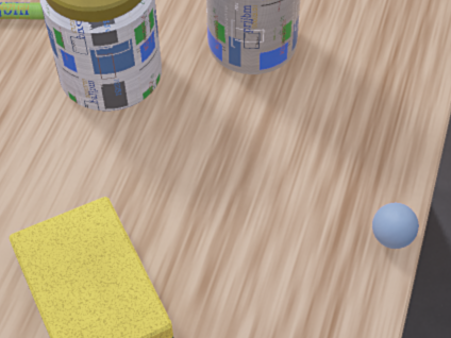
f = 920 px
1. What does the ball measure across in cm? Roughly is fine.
Approx. 3 cm.
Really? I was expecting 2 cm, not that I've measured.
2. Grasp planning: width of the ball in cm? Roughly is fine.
Approx. 3 cm.
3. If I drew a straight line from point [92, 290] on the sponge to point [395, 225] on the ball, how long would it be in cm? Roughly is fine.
Approx. 21 cm.
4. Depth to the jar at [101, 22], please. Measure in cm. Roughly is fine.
Approx. 65 cm.
